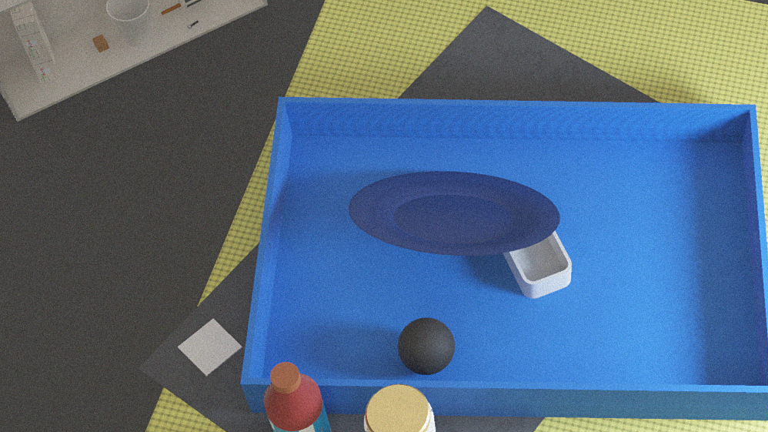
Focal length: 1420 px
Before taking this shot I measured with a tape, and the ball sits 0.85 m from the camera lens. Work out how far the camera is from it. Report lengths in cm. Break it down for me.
Distance ≈ 85.0 cm (as stated)
No estimate is needed, so the answer is 85.0 cm.
